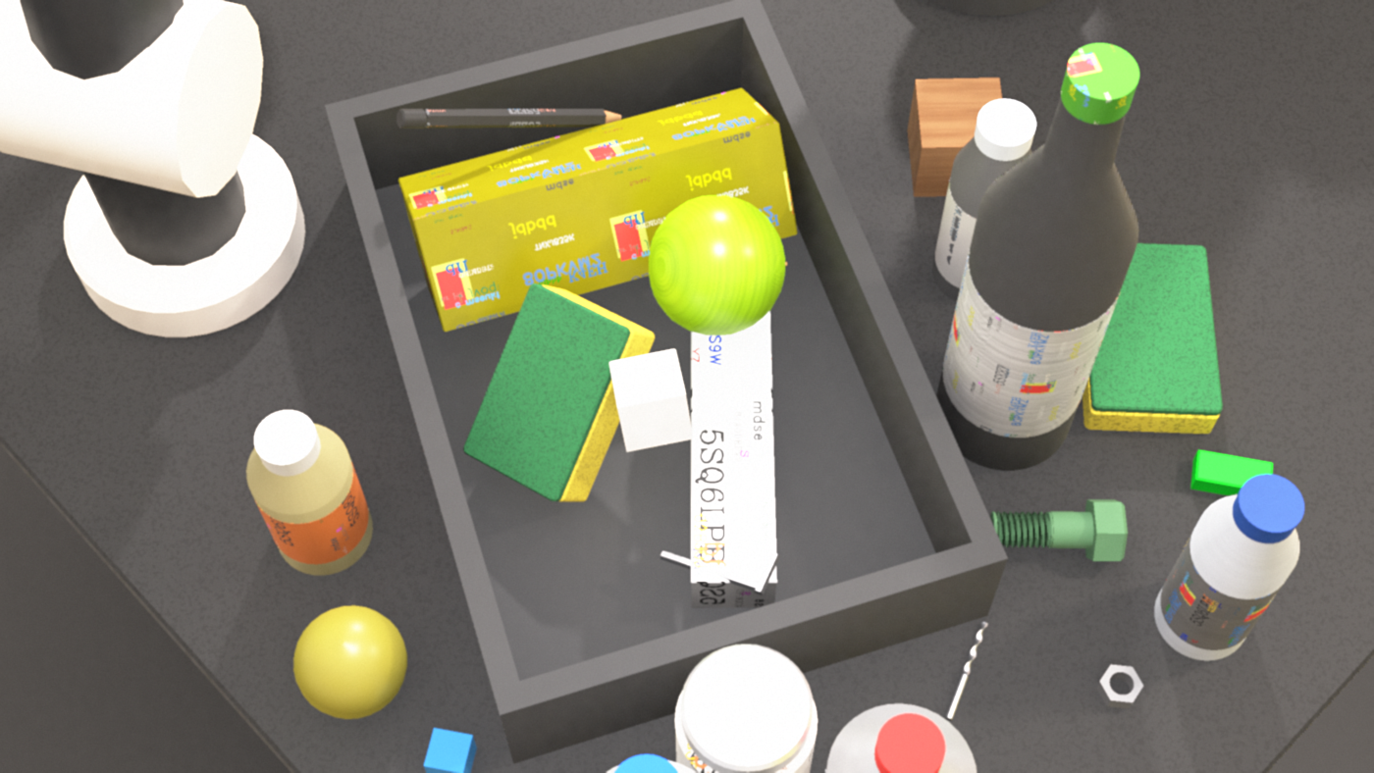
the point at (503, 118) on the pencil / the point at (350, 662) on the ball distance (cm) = 31.5
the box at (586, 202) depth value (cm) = 101.7
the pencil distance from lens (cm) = 103.9
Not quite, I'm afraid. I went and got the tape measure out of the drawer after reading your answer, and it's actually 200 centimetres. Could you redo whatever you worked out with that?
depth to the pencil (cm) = 200
